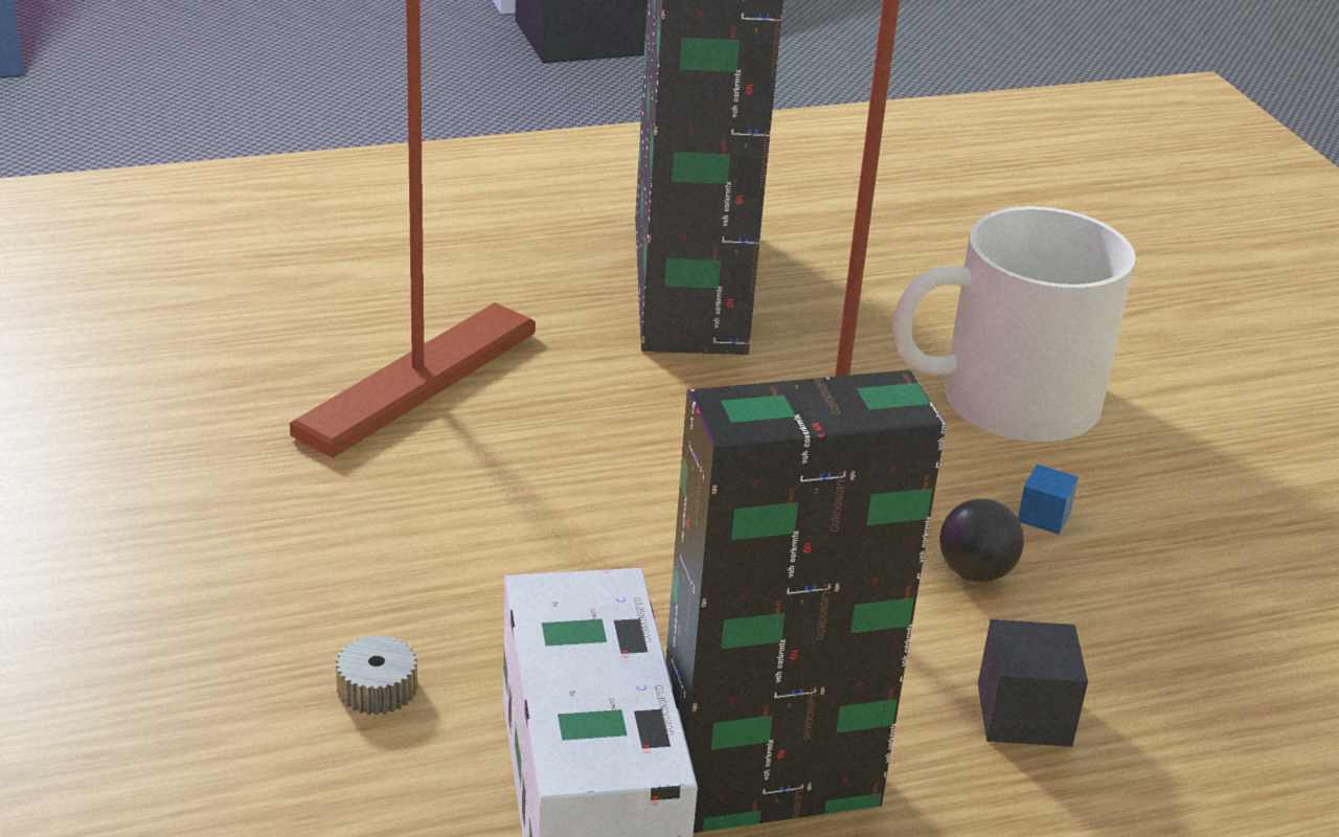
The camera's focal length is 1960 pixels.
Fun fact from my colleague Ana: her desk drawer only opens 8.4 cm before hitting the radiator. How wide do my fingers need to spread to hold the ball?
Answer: roughly 3.9 cm
